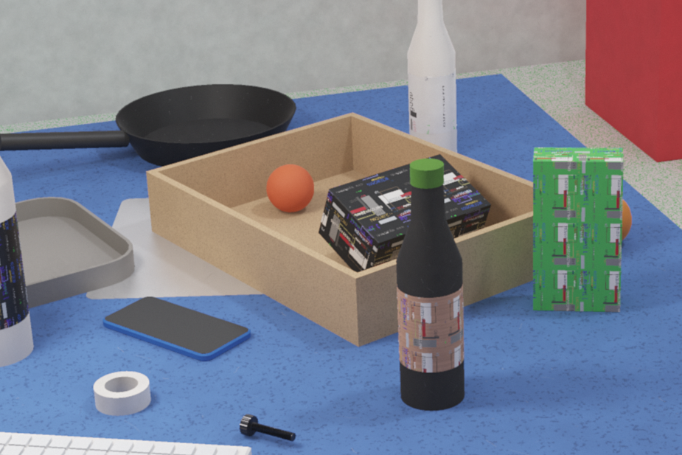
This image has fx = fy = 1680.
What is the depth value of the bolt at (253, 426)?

1.51 m.

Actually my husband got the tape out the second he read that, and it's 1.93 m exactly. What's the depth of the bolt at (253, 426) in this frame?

1.93 m.

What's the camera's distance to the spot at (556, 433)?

1.91 m.

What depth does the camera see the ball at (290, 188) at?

2.51 m.

